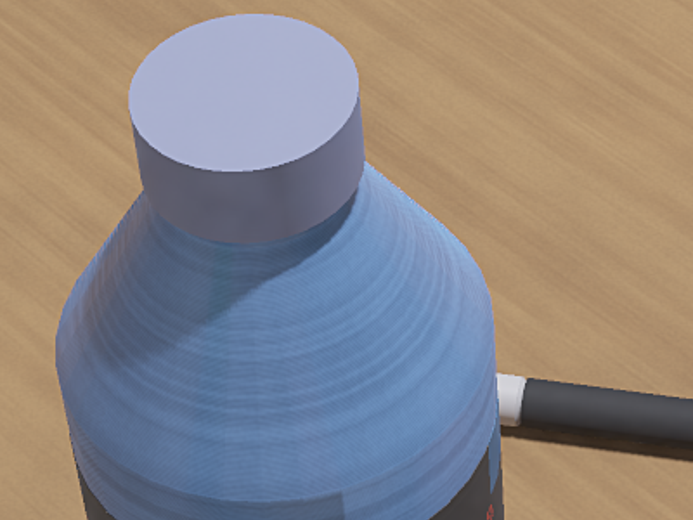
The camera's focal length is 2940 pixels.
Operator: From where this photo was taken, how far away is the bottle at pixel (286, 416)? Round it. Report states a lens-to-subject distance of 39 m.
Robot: It looks closer to 39 cm, so I'd double-check that 39 m.
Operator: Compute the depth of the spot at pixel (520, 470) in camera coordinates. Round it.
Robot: 53 cm.
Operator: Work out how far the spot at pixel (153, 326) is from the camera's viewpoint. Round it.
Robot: 39 cm.
